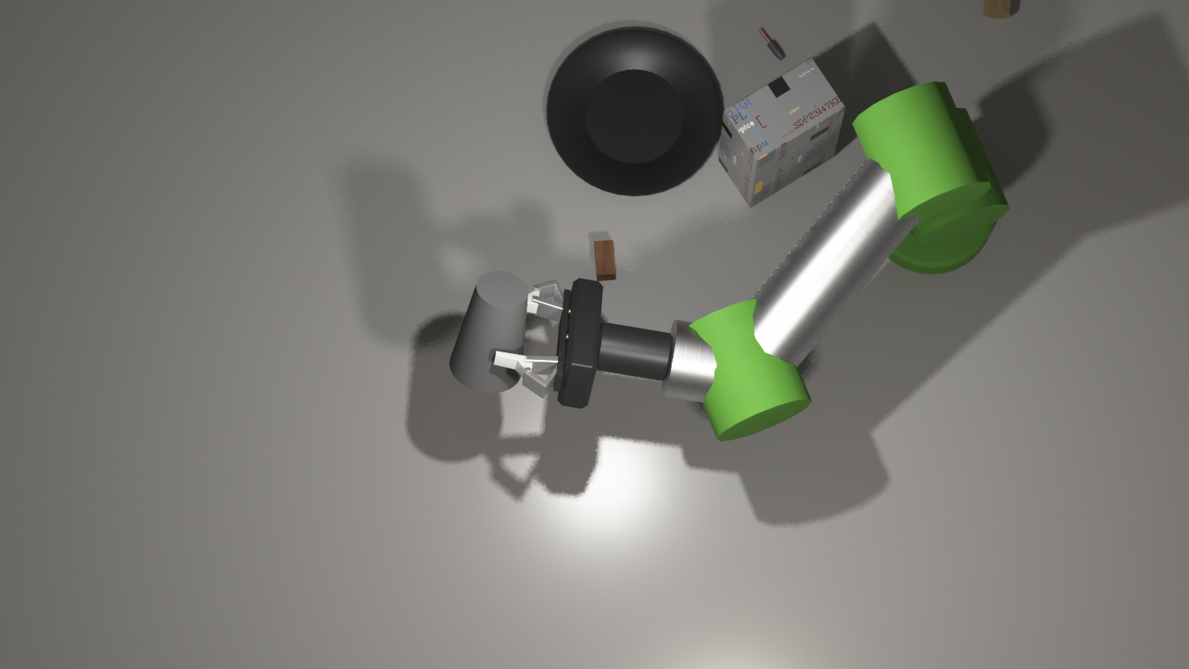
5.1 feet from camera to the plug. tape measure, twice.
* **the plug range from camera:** 5.1 feet
